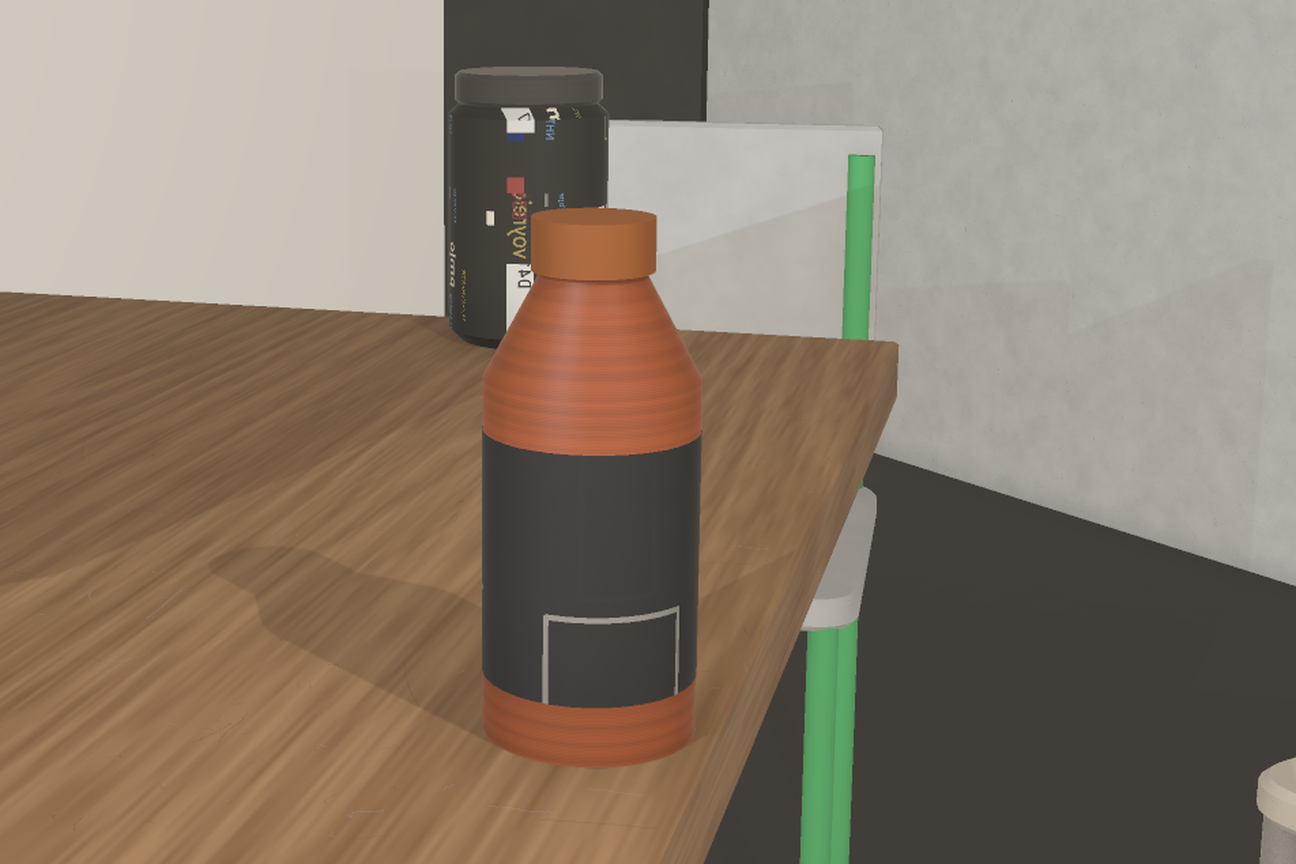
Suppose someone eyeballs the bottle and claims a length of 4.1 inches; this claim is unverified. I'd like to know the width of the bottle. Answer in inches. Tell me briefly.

The bottle measures 2 inches across.

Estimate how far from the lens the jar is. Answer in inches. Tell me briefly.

The camera sees the jar at a depth of 37 inches.

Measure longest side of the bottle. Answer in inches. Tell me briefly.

The span of the bottle along its longest direction is 5.2 inches.

